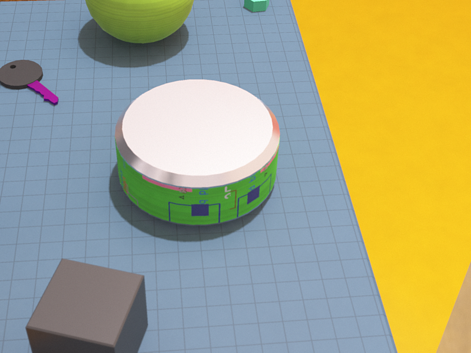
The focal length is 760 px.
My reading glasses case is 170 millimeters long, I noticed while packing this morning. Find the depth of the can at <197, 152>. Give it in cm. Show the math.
Actual size ≈ 8.2 cm
Endpoints: (115, 144), (277, 160)
Size in pixels = √((277 - 115)² + (160 - 144)²) = 163 px
Distance from the camera = focal length × actual size / size in pixels = 760 × 8.2 / 163 = 38.2 cm
